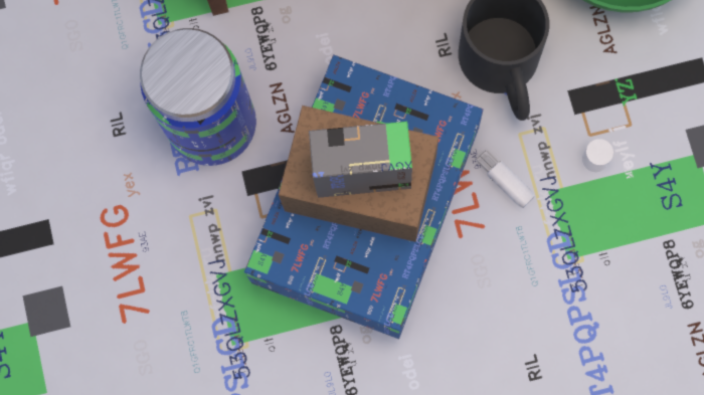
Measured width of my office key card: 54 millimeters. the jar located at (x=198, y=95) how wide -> 73 millimeters, roughly.
